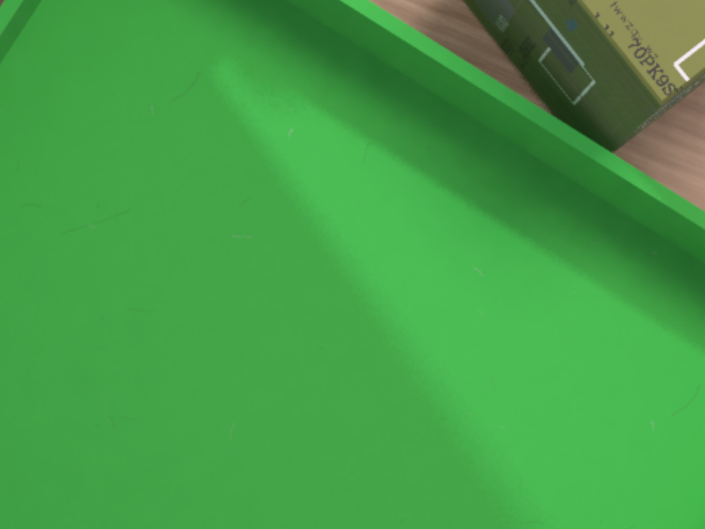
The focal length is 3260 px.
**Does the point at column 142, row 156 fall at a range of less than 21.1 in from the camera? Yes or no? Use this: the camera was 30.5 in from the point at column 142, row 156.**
No.

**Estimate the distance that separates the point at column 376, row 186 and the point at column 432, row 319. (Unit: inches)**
About 1.4 in.

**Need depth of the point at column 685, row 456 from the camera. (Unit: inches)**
About 30.6 in.

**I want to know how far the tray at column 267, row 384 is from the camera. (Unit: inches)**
About 30.3 in.

